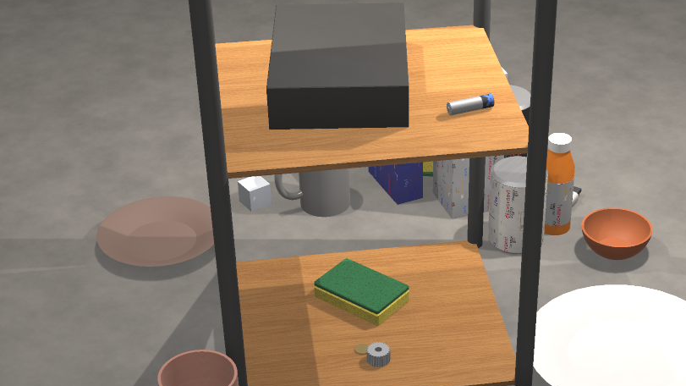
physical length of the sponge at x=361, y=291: 10 centimeters
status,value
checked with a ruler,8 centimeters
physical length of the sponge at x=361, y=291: 8 centimeters
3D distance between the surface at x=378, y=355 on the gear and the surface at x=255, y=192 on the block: 29 centimeters
